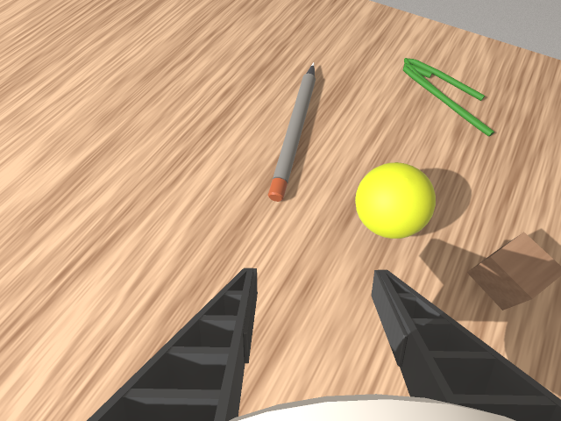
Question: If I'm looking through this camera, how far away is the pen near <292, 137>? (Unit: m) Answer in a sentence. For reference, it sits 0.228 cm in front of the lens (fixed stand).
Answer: Roughly 0.228 m. The 0.228 cm figure must have the wrong number or unit.

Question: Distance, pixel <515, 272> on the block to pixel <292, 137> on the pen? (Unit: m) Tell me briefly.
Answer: Close to 0.148 m.

